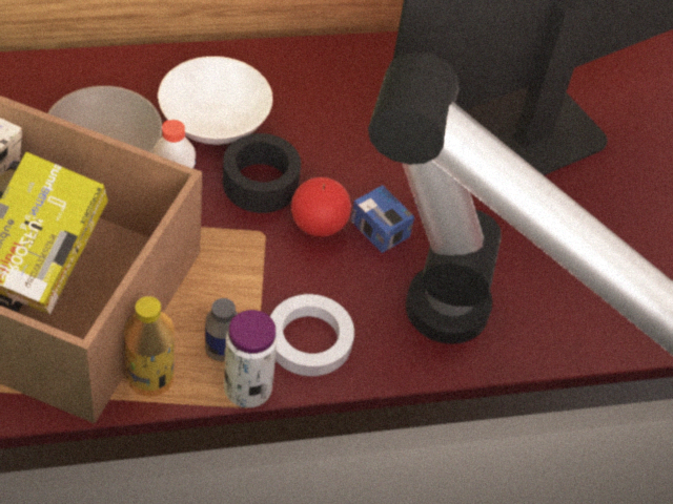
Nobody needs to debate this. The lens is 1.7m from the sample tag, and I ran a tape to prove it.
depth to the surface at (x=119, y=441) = 2.48m
